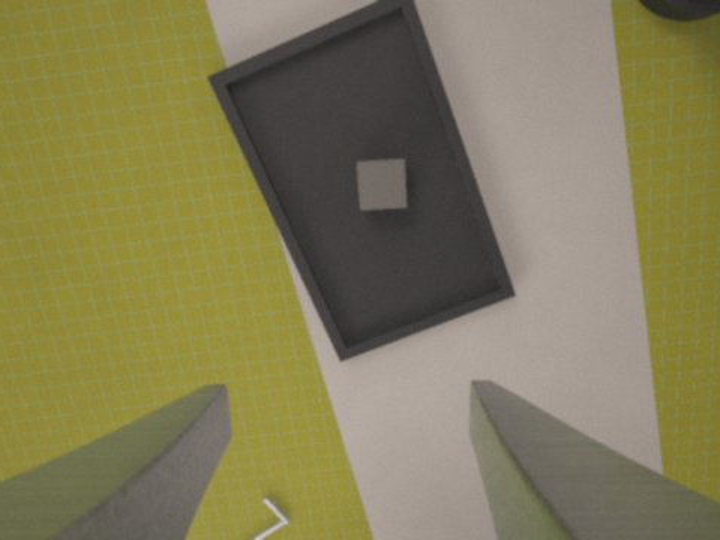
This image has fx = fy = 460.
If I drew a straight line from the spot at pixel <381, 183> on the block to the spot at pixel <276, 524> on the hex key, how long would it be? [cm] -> 27.2 centimetres
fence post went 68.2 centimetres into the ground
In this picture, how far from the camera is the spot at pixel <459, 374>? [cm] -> 32.4 centimetres
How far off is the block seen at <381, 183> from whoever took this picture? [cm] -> 26.3 centimetres
